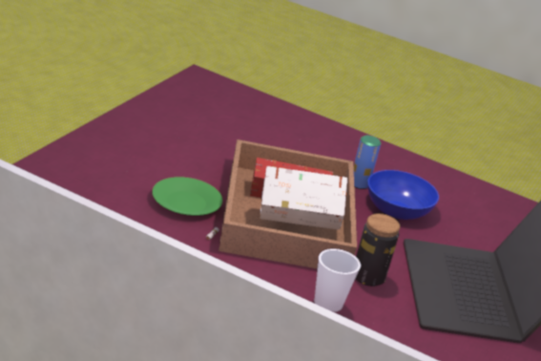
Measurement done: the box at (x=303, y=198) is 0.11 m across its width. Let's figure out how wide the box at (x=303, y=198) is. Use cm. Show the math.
Actual size = 11.0 cm (from the question)
Answer: 11.0 cm
